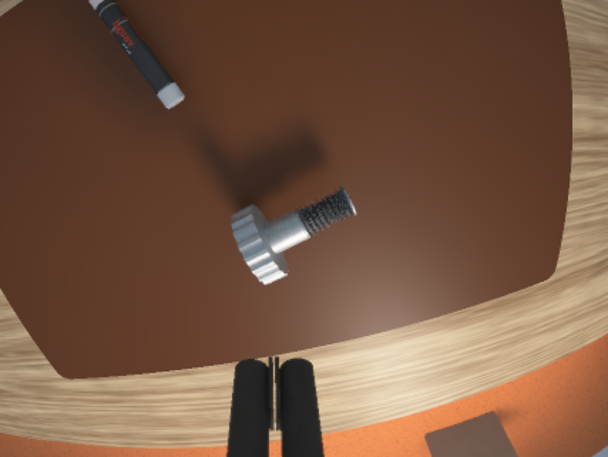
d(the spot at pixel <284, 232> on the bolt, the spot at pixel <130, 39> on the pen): 117 millimeters
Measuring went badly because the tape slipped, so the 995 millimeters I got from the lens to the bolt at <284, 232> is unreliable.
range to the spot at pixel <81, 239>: 170 millimeters
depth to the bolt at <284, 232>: 155 millimeters
